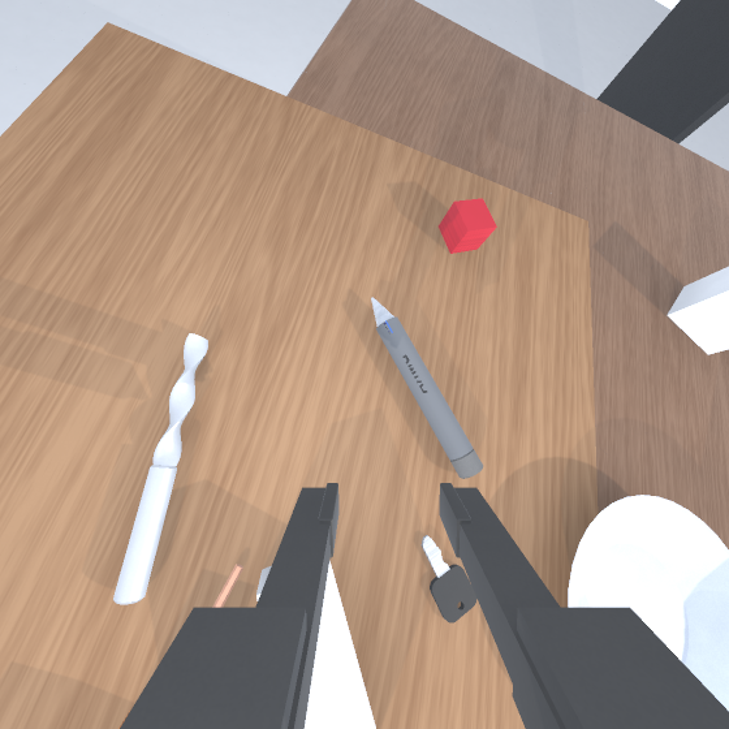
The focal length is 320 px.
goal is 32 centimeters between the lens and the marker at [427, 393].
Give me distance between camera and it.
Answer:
That's 19.8 centimeters.
